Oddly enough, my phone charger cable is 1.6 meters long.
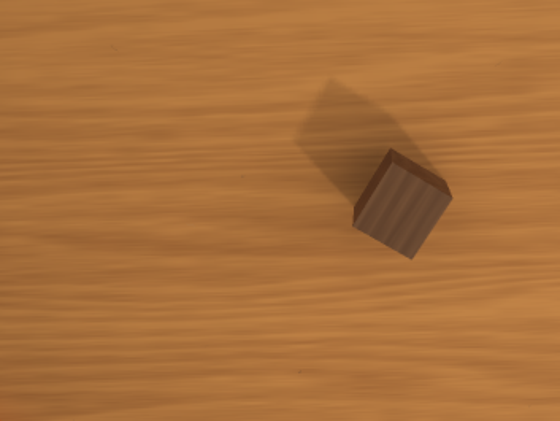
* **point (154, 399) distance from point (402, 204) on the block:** 0.205 meters.
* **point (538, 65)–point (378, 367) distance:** 0.196 meters.
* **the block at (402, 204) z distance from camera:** 0.335 meters.
